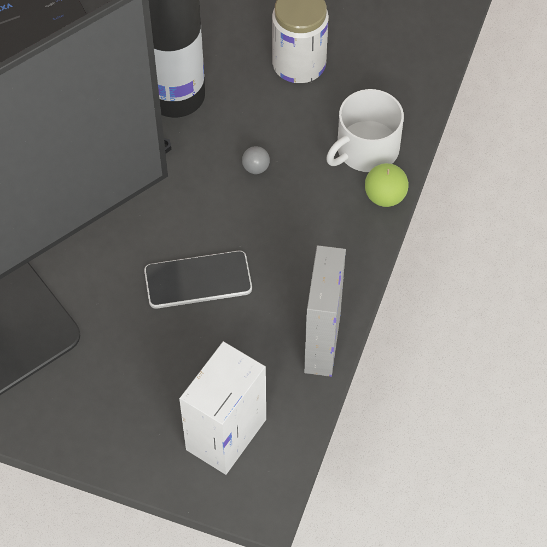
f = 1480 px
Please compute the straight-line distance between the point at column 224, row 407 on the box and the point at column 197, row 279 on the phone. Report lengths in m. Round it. 0.3 m
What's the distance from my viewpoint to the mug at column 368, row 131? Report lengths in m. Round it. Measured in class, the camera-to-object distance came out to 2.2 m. 2.2 m
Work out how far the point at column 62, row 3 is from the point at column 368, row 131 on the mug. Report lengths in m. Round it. 0.5 m
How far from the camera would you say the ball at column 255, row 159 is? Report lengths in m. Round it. 2.1 m
